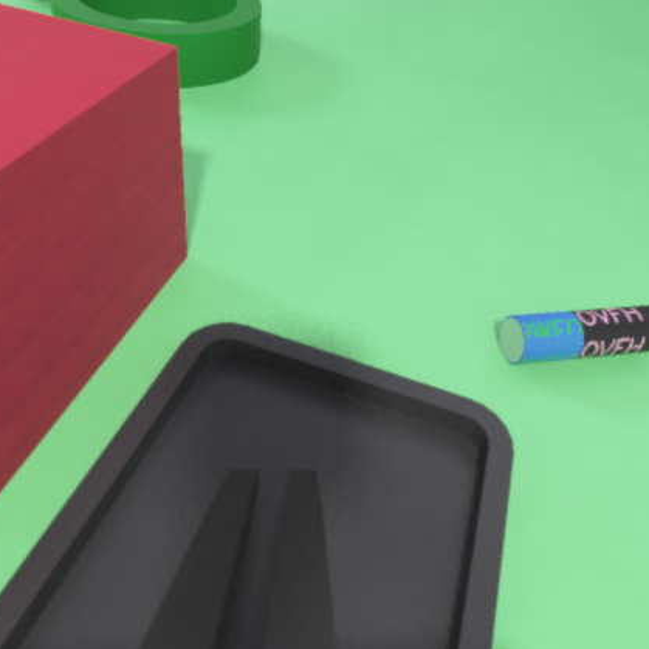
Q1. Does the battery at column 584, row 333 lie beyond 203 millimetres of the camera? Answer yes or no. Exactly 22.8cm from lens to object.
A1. yes

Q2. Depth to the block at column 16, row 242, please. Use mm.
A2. 148 millimetres

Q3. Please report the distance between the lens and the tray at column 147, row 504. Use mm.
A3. 172 millimetres

